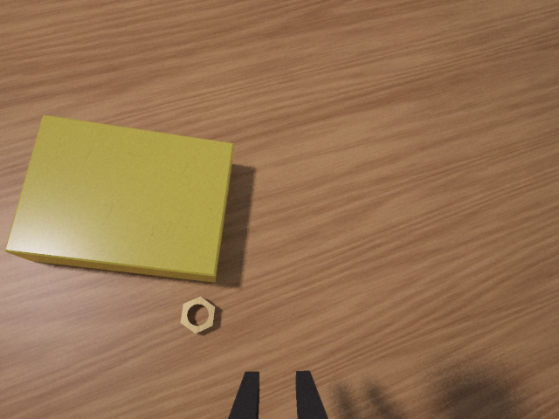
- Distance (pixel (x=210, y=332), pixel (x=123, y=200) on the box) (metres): 0.081
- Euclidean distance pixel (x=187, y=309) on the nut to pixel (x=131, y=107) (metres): 0.122
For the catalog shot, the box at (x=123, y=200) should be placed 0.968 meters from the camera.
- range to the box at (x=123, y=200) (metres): 0.208
